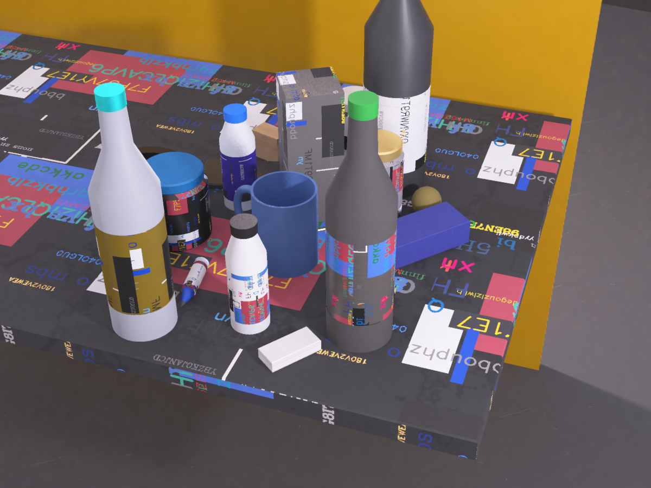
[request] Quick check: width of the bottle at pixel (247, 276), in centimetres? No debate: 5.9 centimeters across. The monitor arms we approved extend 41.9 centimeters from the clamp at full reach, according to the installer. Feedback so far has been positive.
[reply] The span of the bottle at pixel (247, 276) from edge to edge is 5.9 centimetres.
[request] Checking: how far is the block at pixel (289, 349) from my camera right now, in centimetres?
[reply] The camera is separated from the block at pixel (289, 349) by 142.8 centimetres.
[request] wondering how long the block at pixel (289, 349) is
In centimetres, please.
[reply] The overall length of the block at pixel (289, 349) works out to 8.9 centimetres.
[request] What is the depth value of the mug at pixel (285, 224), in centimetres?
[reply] The mug at pixel (285, 224) sits 152.8 centimetres from the camera.
